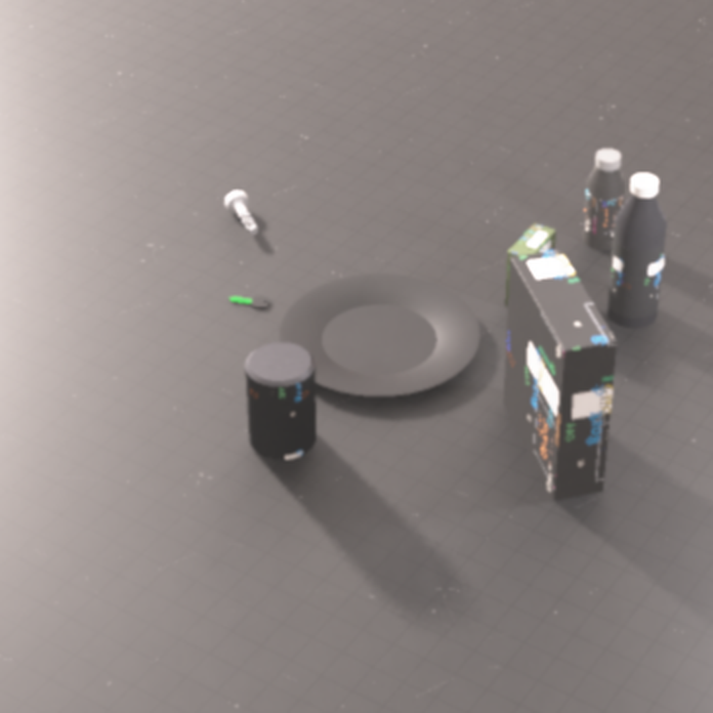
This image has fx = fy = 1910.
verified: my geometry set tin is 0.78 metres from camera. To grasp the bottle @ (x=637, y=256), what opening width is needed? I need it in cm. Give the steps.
Distance from the camera ≈ 222.0 cm
Edge pixels: (612, 248), (662, 253)
Span in the image = sqrt((662 - 612)^2 + (253 - 248)^2) = 50 px
True span = distance from the camera * span in the image / focal length = 222.0 * 50 / 1910 = 5.8 cm
